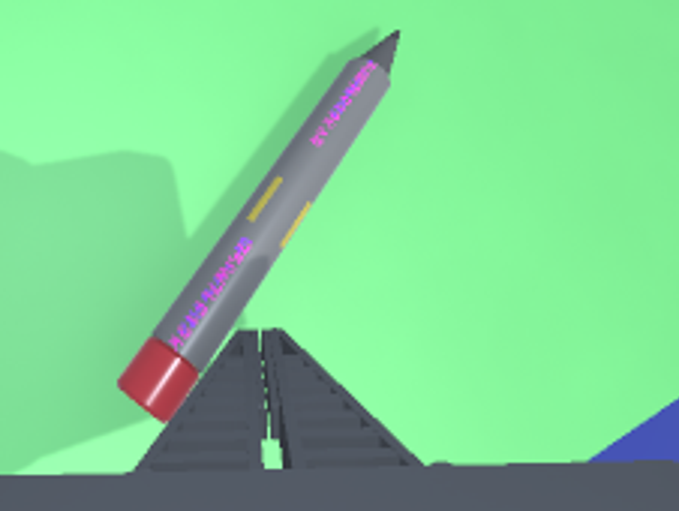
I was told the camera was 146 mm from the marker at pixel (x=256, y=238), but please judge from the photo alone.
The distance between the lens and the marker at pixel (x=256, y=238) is 137 mm.
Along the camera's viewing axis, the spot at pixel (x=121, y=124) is 131 mm out.
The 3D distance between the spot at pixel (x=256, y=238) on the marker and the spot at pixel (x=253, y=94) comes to 45 mm.
